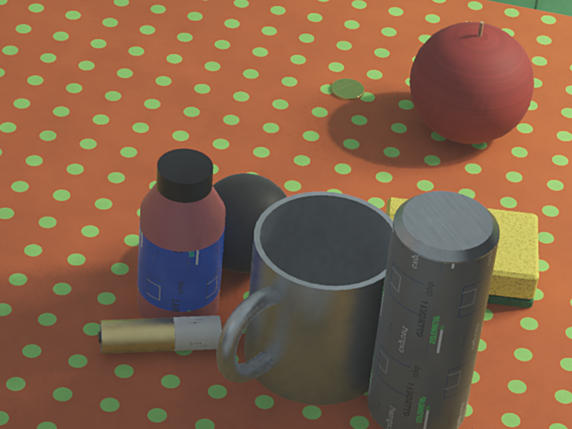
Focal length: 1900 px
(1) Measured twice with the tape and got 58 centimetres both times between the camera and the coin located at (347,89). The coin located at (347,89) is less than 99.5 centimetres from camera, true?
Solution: Yes
